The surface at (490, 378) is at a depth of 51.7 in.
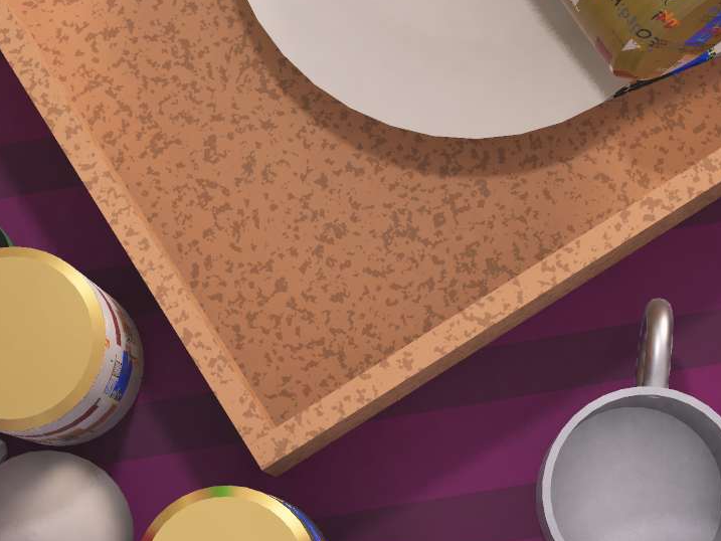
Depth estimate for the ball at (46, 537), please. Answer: 48.4 in
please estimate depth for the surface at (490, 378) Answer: 51.7 in
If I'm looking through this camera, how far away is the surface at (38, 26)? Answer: 52.7 in
